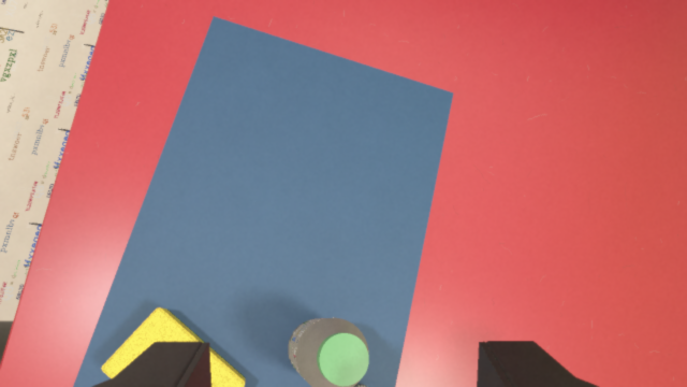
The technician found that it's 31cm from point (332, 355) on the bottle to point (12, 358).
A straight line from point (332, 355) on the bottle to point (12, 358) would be 31cm long.
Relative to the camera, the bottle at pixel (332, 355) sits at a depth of 34cm.
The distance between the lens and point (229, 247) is 50cm.
